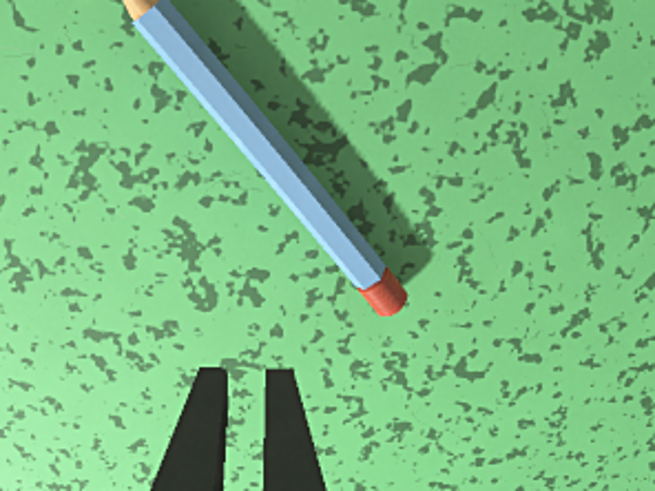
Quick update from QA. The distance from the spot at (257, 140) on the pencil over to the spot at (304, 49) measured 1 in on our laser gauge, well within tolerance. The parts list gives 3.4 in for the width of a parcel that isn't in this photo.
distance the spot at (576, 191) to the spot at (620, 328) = 2.1 in
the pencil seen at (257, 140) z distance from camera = 7.4 in
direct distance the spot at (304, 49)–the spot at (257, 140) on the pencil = 1 in
